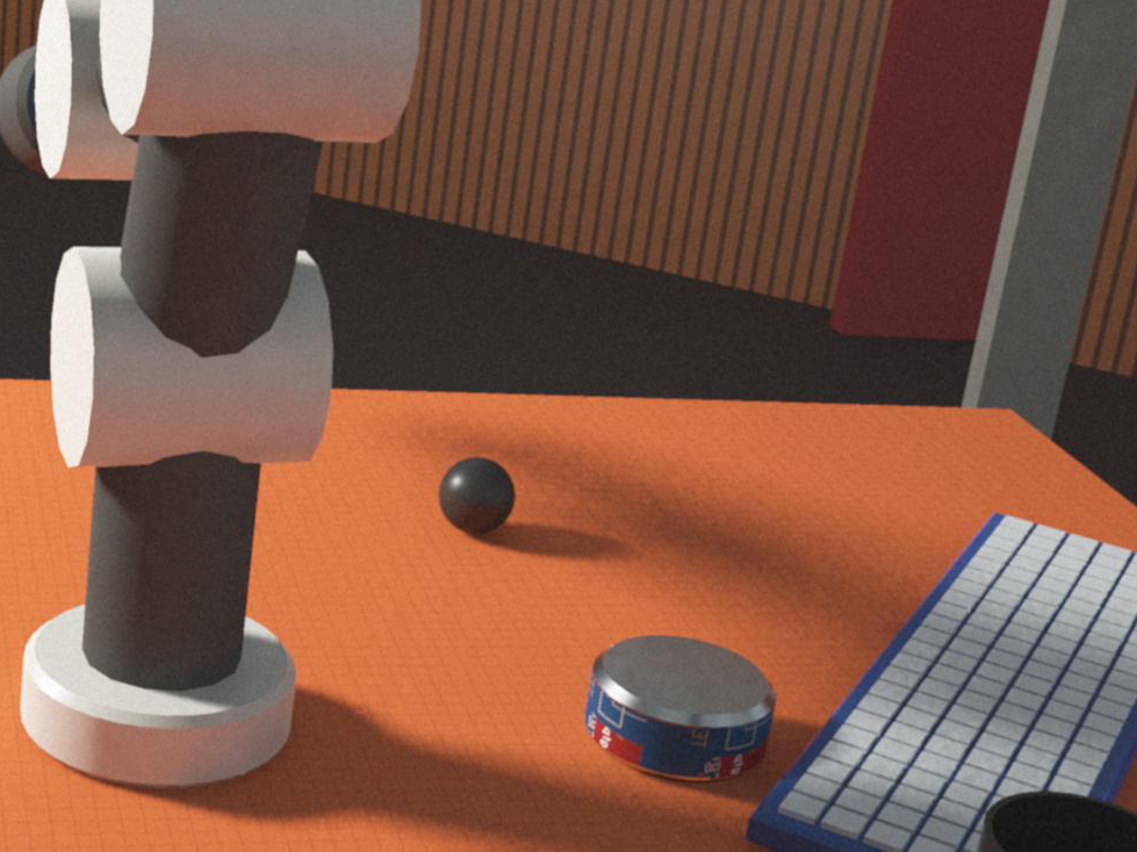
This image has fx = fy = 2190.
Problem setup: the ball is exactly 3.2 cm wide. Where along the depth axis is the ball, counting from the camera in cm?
approximately 90.8 cm
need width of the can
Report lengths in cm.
approximately 6.3 cm
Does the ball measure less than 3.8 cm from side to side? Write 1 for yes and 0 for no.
1
